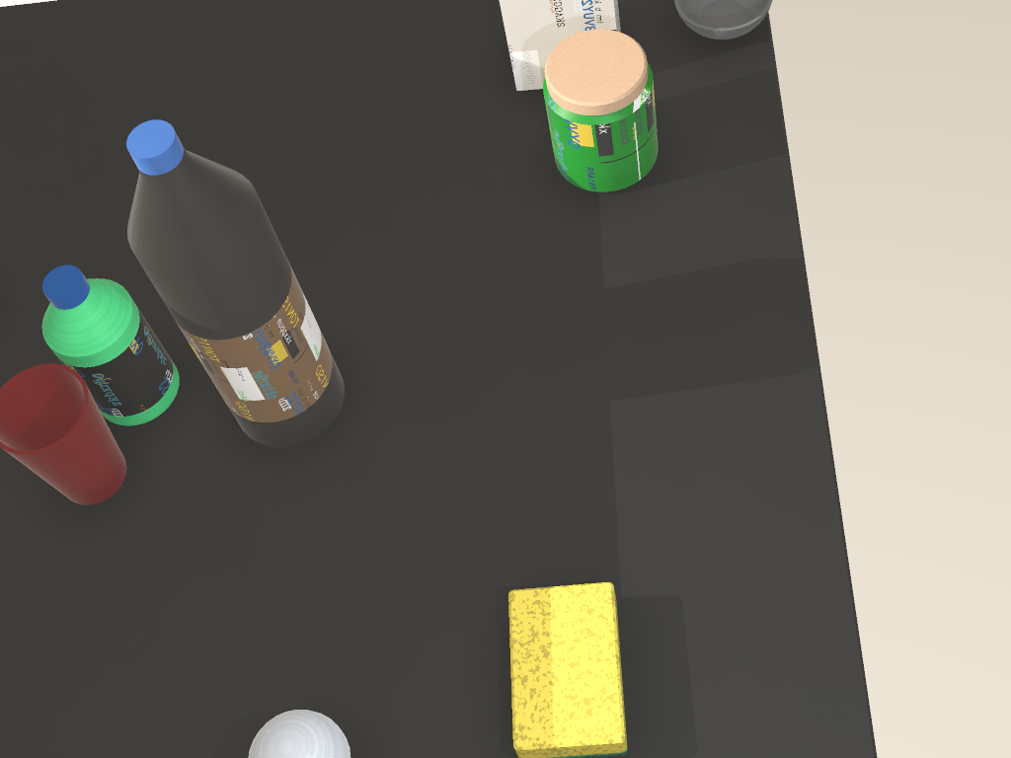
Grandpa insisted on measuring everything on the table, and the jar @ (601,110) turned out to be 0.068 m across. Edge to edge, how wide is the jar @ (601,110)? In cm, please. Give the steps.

Actual size = 6.8 cm, as given
There's nothing to calculate: the width is 6.8 cm.
